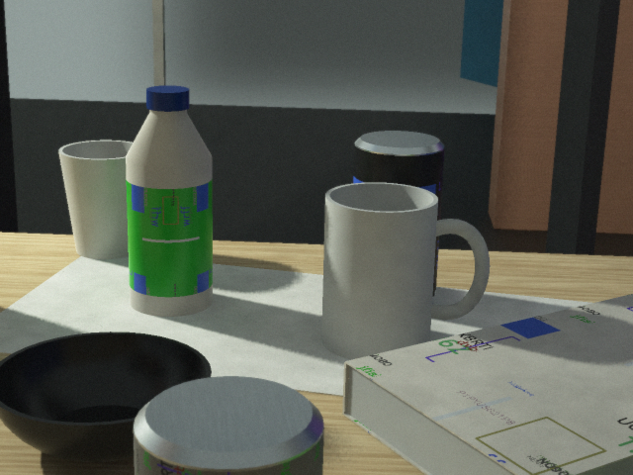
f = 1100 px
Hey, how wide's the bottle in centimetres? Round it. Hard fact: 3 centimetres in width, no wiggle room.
3 centimetres
